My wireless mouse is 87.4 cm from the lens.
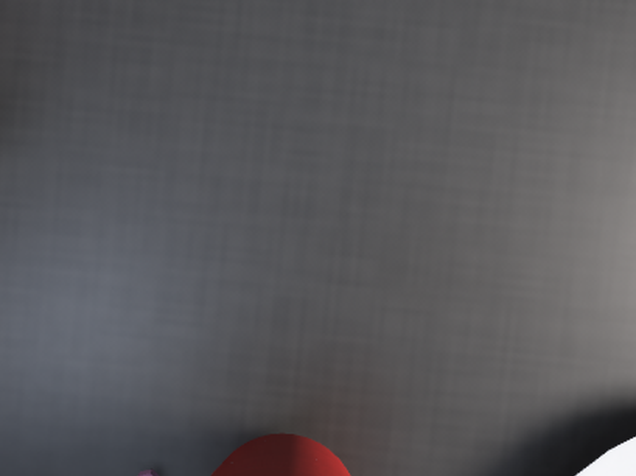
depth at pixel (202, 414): 29.5 cm
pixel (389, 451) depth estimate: 29.6 cm
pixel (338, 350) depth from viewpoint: 29.4 cm
